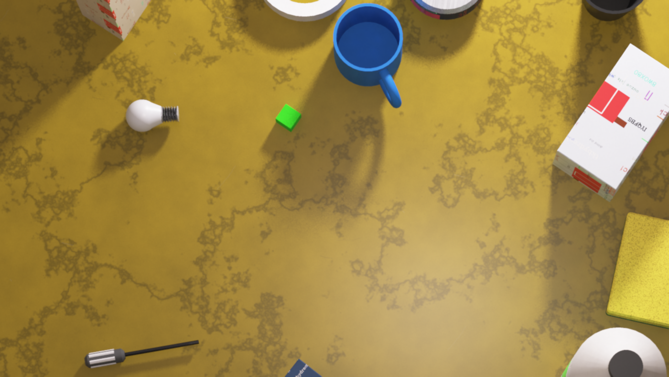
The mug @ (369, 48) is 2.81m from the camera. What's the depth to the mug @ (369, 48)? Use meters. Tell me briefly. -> 2.81m.
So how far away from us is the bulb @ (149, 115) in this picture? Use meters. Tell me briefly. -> 2.78m from the camera.
